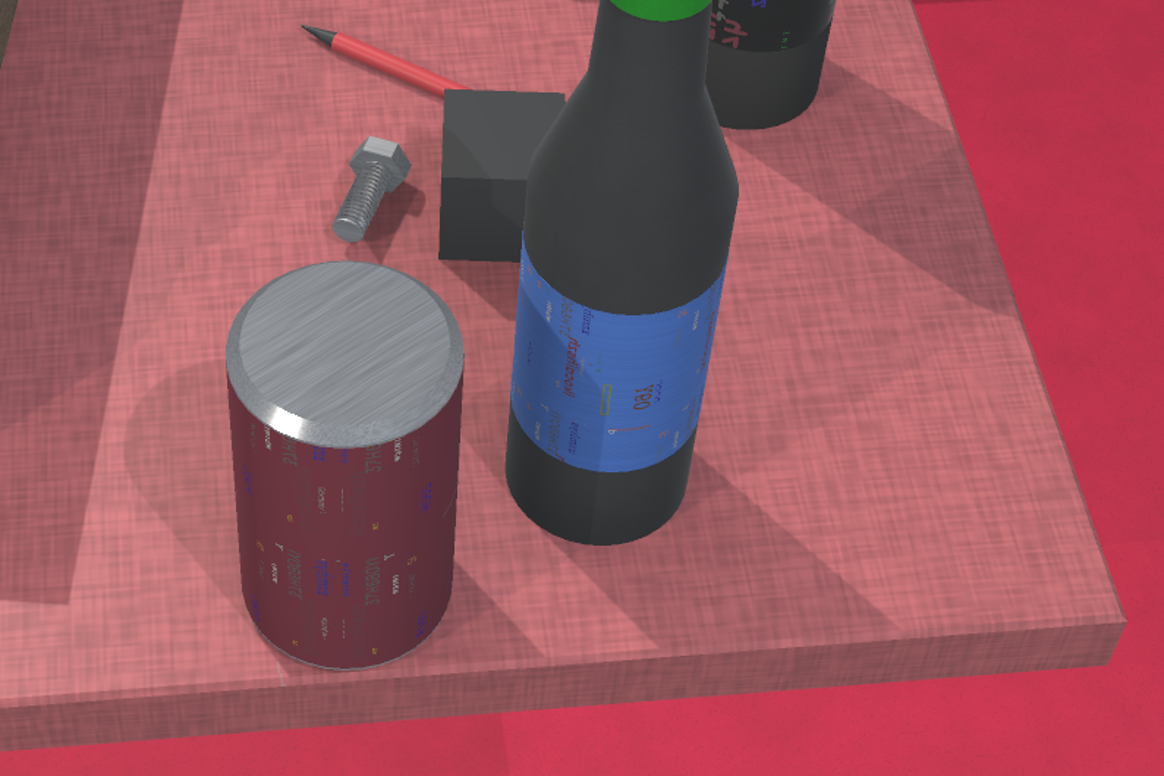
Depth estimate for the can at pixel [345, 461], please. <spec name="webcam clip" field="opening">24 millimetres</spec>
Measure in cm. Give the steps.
True size ≈ 6.3 cm
Edge pixels: (233, 465), (458, 465)
Size in pixels = 458 - 233 = 225 px
Focal length ≈ 2340 px
Depth = focal length * true size / size in pixels = 2340 * 6.3 / 225 = 65.5 cm
